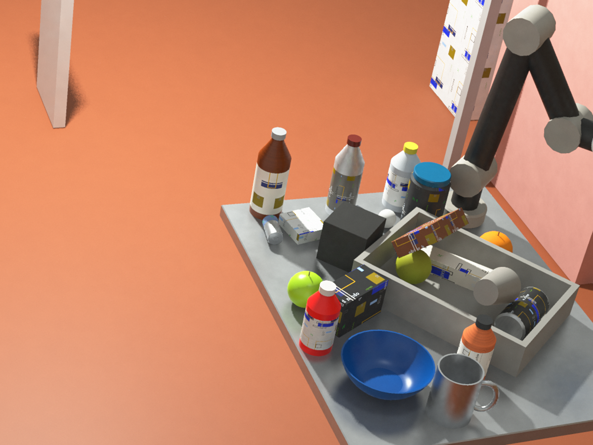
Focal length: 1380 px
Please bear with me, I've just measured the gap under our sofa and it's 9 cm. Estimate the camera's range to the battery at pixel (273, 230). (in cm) 282 cm.
